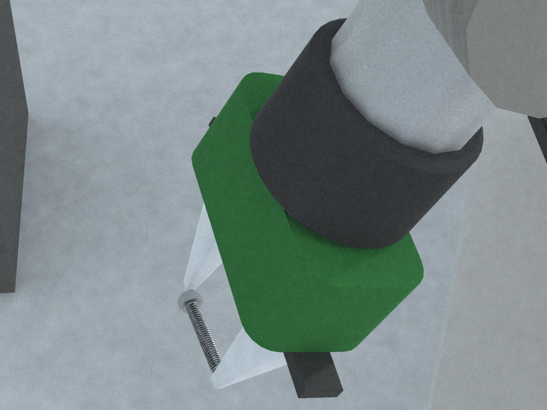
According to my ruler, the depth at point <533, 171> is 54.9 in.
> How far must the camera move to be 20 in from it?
Going by the figure you gave, it's 34.9 in.
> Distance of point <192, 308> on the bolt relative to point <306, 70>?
I get 6.3 in.
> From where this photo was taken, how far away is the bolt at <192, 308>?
20 in.
